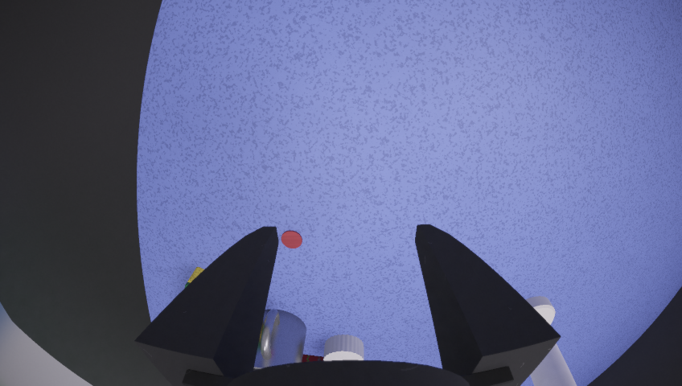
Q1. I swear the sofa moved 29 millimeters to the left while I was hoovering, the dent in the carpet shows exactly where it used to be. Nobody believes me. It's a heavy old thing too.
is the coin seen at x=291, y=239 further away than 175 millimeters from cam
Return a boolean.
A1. True

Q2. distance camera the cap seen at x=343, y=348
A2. Approximately 320 millimeters

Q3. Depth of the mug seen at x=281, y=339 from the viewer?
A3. Approximately 286 millimeters

